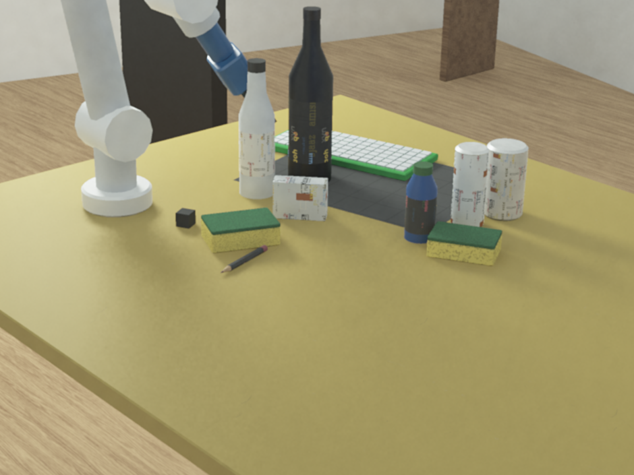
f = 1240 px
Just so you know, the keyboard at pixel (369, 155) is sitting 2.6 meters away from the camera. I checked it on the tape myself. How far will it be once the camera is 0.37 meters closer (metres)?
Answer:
2.23 meters
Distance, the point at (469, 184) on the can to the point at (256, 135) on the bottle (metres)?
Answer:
Approx. 0.42 meters
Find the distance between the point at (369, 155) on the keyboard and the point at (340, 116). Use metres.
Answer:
Approx. 0.32 meters
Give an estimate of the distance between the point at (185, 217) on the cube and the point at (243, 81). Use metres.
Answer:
Approx. 0.33 meters
